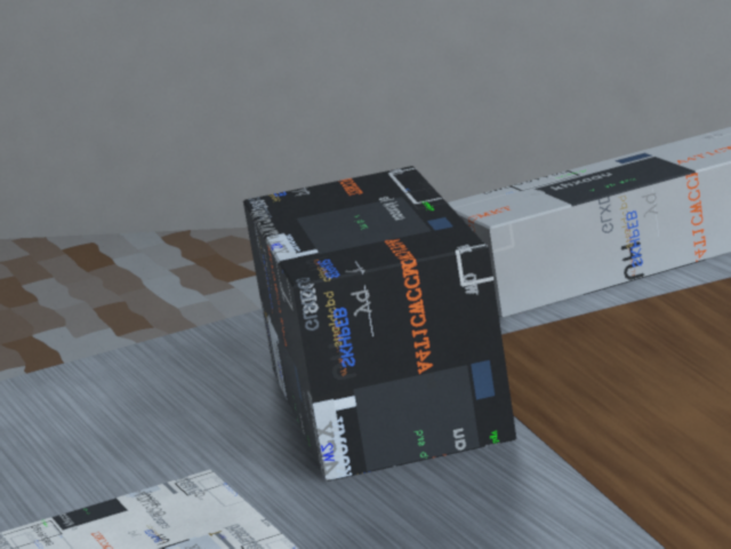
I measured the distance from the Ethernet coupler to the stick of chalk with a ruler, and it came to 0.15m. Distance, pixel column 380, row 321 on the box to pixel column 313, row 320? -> about 0.023m
